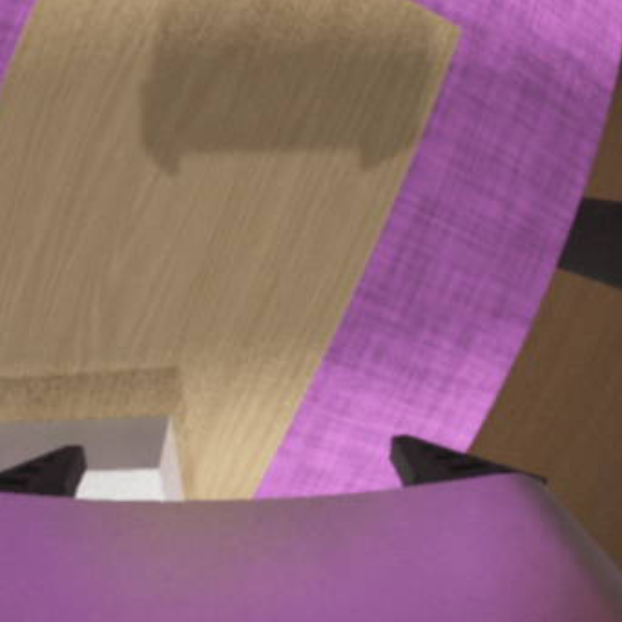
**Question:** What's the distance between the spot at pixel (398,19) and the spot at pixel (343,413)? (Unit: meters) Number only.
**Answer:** 0.213

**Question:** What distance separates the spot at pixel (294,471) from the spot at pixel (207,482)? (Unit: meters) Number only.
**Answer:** 0.051

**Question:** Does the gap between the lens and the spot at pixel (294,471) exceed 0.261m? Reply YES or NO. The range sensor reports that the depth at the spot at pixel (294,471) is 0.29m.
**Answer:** YES

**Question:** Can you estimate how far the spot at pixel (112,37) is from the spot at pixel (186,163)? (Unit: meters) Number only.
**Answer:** 0.076

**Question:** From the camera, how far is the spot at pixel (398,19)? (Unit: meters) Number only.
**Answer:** 0.233

